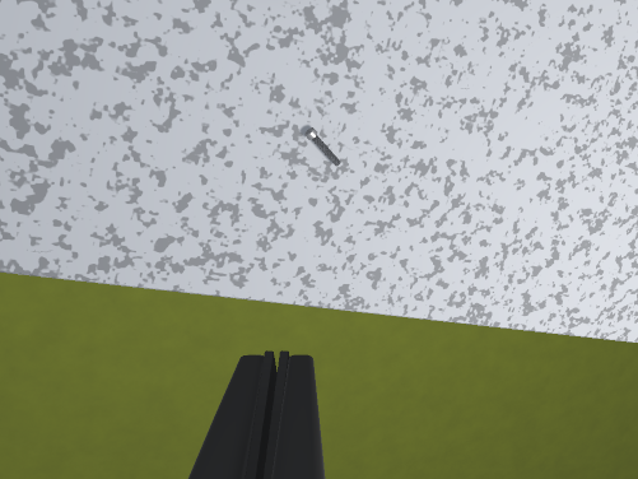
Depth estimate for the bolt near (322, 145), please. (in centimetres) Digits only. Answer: 47.4
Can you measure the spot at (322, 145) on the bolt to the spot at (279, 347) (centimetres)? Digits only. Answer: 101.9
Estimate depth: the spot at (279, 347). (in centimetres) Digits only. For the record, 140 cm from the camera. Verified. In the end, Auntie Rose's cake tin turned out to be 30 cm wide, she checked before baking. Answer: 140
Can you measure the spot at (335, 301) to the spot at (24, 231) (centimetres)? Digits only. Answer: 25.3
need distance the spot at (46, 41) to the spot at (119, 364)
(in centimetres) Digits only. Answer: 103.3
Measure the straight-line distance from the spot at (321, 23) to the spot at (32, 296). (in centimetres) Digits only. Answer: 99.3
